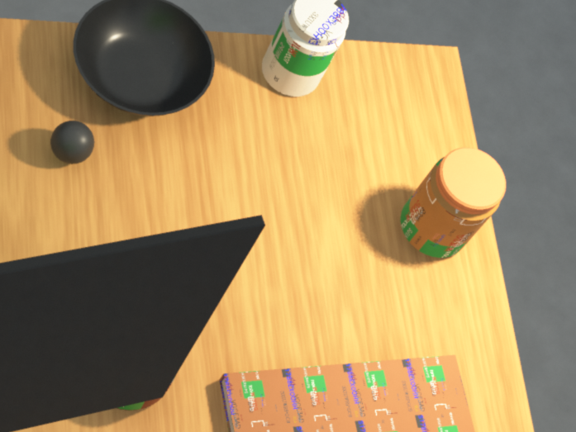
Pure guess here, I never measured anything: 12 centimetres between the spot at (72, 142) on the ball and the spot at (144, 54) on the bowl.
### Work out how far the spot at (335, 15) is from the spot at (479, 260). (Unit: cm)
29.6

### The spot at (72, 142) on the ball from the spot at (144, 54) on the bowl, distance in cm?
16

